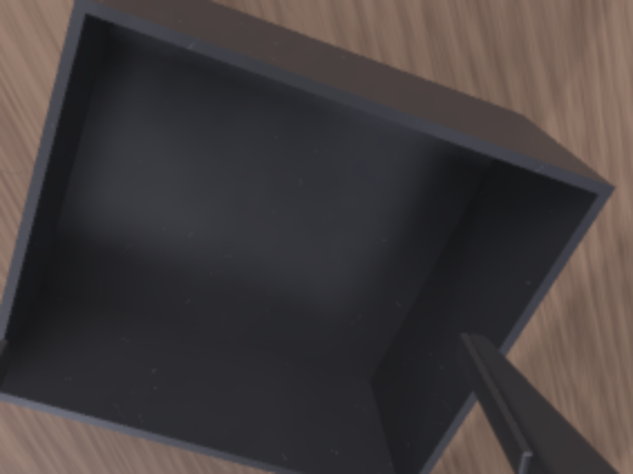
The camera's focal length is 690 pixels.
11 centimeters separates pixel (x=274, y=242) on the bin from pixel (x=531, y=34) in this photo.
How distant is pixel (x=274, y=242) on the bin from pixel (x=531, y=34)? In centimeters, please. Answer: 11
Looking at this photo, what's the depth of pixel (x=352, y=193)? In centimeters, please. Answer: 24.7
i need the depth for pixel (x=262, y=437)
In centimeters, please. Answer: 23
